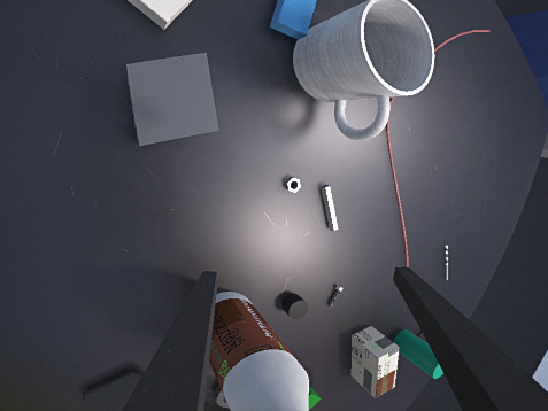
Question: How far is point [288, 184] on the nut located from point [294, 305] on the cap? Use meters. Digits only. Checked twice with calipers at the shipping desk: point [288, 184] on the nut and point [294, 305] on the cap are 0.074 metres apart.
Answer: 0.074

